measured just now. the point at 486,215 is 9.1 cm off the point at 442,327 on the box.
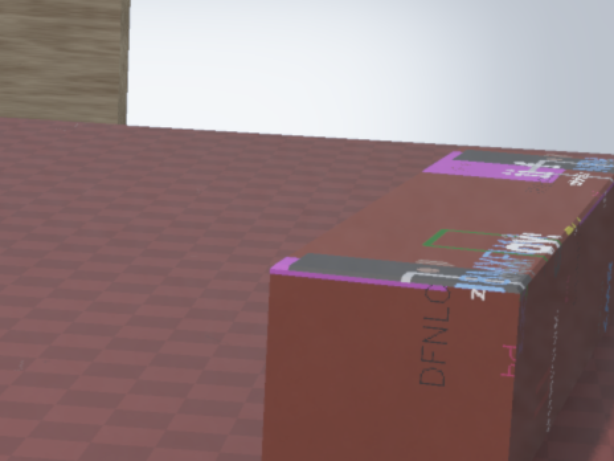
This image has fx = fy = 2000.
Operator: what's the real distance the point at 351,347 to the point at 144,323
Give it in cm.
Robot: 16.9 cm
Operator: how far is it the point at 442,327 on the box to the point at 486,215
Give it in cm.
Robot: 9.1 cm
